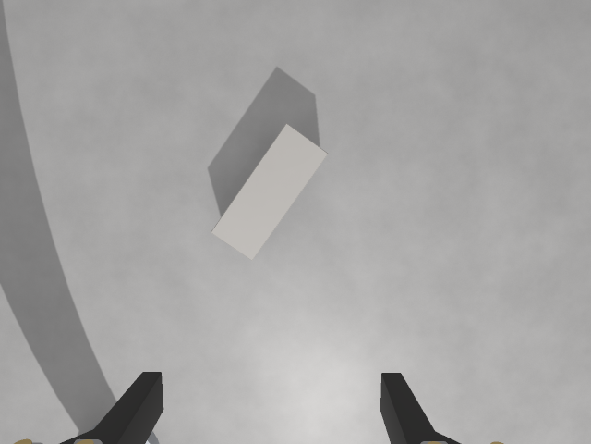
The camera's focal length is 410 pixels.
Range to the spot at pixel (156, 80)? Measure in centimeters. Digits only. 42.2
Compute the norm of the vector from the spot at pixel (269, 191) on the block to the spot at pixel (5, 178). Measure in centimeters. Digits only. 28.6
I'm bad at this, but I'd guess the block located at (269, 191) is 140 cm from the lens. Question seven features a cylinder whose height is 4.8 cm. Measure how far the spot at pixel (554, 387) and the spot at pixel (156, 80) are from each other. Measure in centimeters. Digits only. 55.9
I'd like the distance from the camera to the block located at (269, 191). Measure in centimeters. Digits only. 36.8
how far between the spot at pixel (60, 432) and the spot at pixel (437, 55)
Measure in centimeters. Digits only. 58.4
